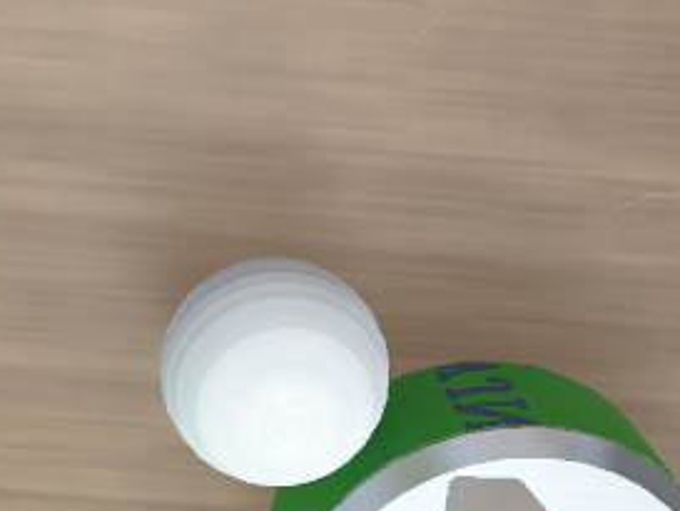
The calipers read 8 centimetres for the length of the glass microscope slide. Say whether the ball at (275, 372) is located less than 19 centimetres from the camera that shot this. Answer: No.
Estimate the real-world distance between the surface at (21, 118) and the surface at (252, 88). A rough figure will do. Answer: 4 centimetres.
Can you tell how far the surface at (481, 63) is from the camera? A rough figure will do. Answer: 26 centimetres.
